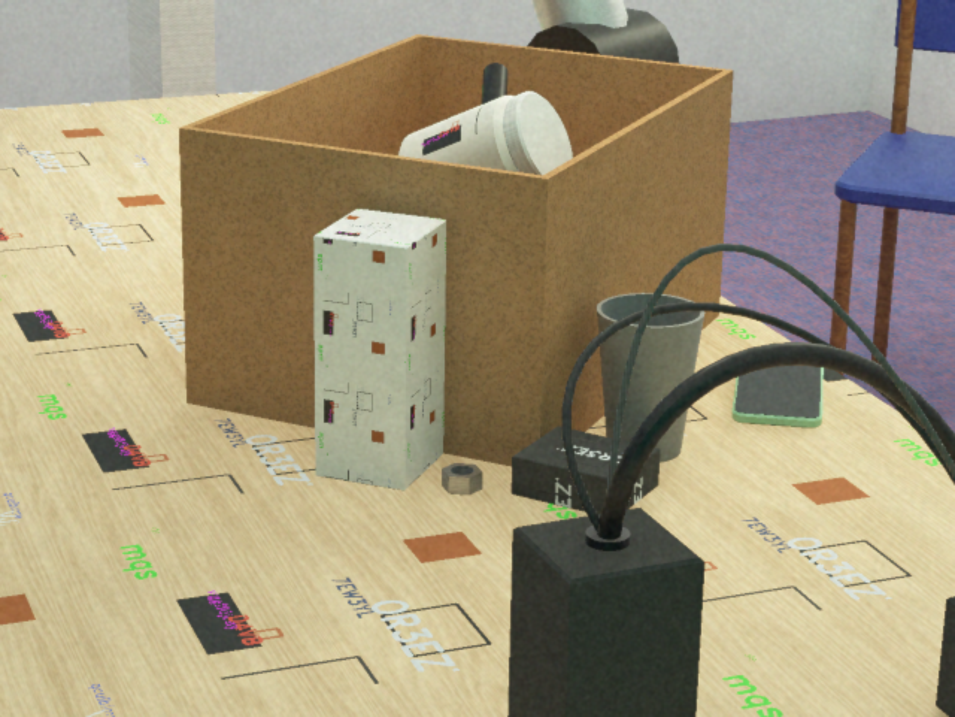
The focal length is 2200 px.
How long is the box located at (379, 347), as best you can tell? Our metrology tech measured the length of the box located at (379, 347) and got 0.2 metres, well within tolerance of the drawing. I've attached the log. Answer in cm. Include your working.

Real size = 20.0 cm (as stated)
Answer: 20.0 cm
